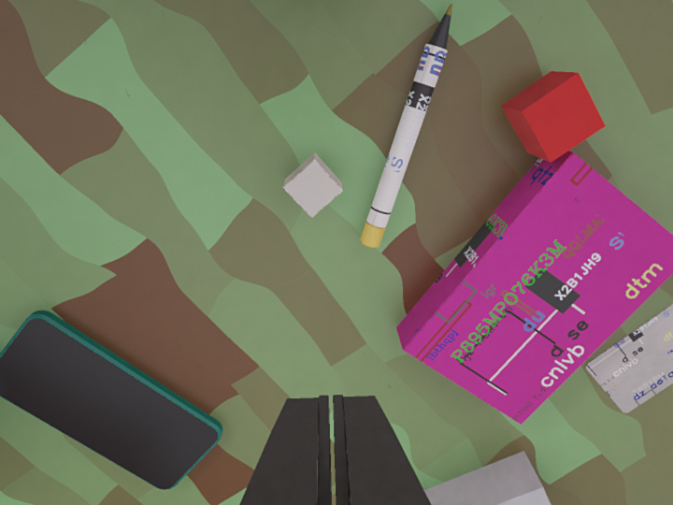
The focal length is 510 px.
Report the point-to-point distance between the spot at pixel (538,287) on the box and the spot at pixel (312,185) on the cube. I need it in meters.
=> 0.14 meters.
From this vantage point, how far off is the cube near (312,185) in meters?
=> 0.272 meters.
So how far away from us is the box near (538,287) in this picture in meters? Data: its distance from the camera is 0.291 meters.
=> 0.291 meters.
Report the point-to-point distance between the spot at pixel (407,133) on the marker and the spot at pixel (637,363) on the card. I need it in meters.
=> 0.226 meters.
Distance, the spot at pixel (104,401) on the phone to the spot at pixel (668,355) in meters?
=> 0.374 meters.
